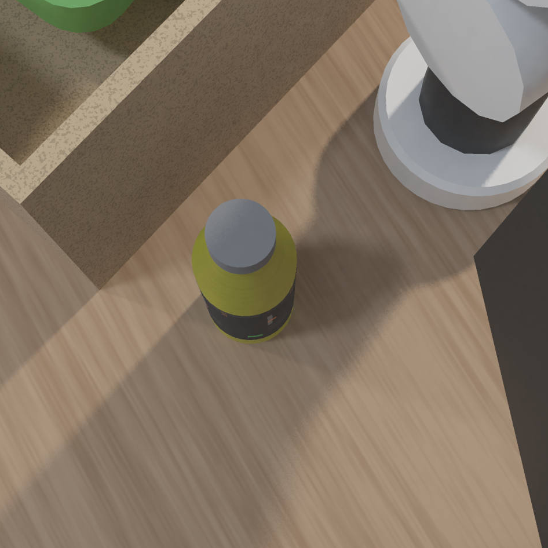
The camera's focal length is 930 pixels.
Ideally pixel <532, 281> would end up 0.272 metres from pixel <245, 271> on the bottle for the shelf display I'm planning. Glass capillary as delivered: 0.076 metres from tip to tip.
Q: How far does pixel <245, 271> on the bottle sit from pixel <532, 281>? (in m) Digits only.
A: 0.121
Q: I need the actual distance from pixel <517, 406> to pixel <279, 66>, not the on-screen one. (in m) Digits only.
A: 0.237
